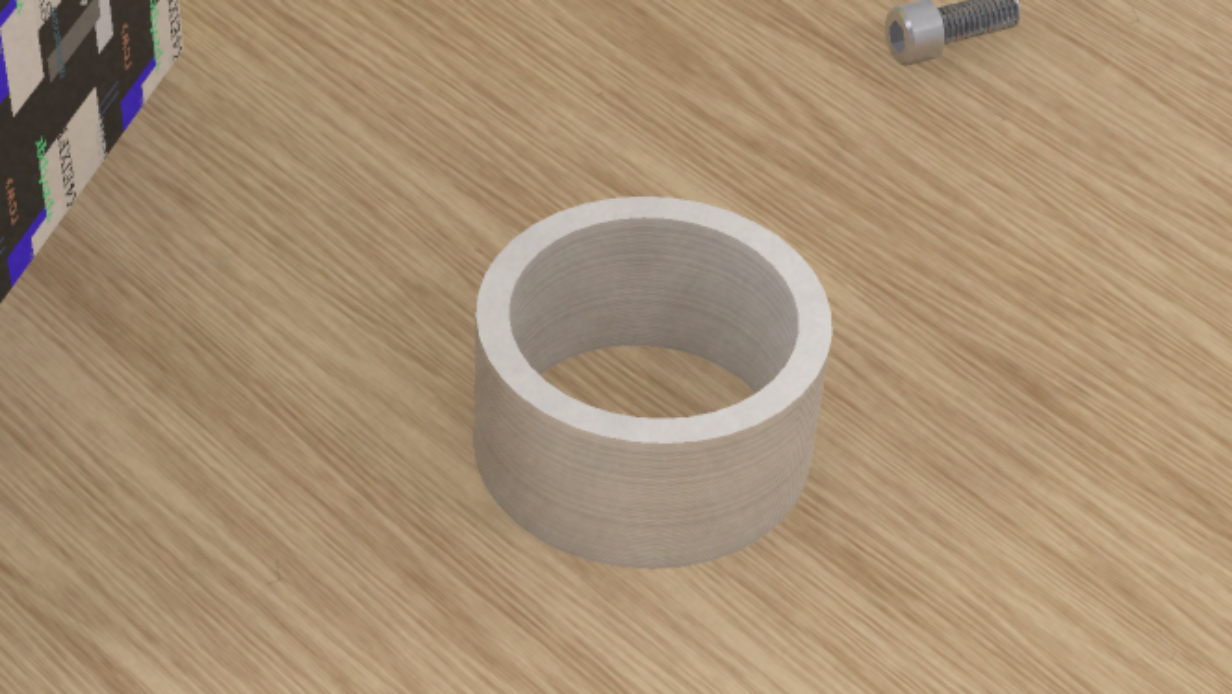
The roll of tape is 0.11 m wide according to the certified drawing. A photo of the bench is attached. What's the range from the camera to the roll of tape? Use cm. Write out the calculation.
Real size ≈ 11.0 cm (from the question)
Endpoints: (476, 379), (823, 386)
Size in pixels = √((823 - 476)² + (386 - 379)²) = 347 px
Focal length ≈ 2690 px
Depth = focal length · real size / size in pixels = 2690 · 11.0 / 347 = 85.3 cm
